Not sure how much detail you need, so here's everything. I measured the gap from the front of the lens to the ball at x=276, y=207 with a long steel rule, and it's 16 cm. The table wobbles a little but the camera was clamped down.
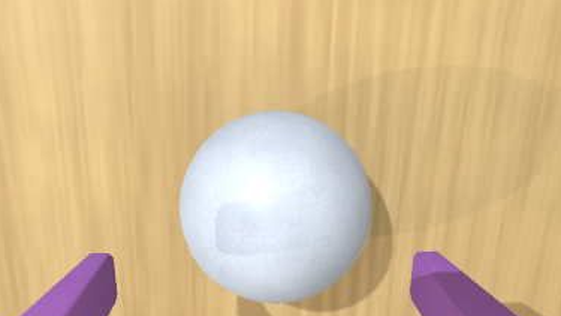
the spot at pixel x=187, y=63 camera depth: 22.5 cm.
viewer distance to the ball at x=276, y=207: 16 cm.
